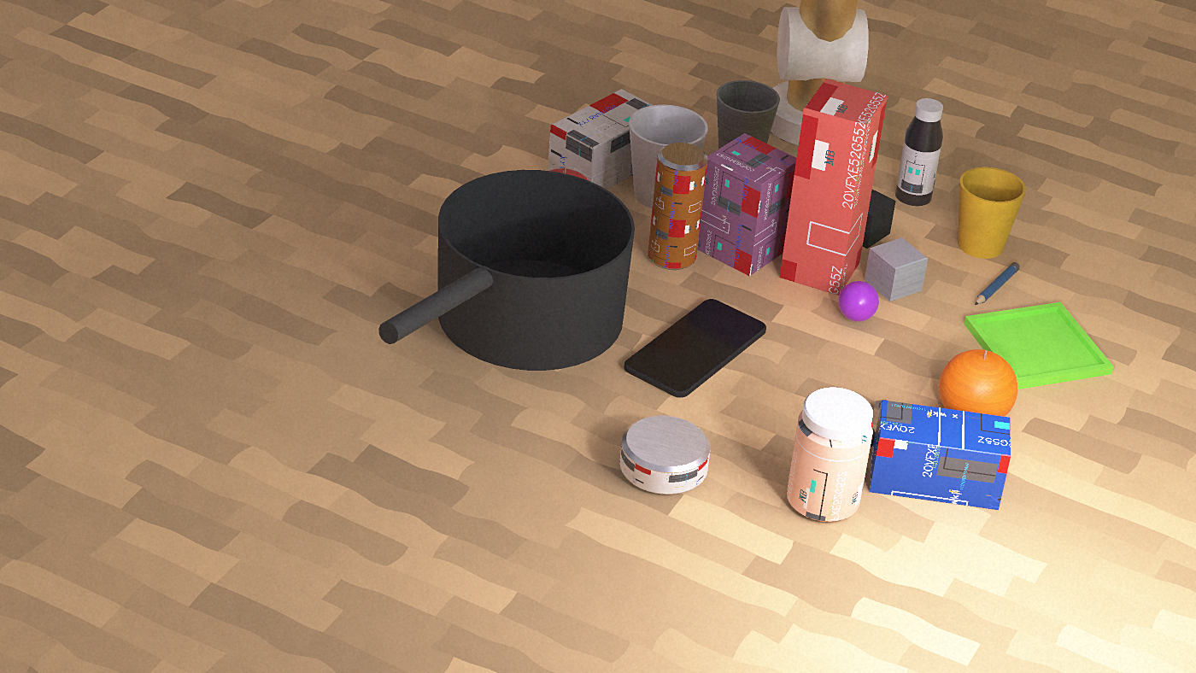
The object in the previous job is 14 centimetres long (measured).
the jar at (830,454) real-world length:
13 centimetres
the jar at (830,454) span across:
7 centimetres
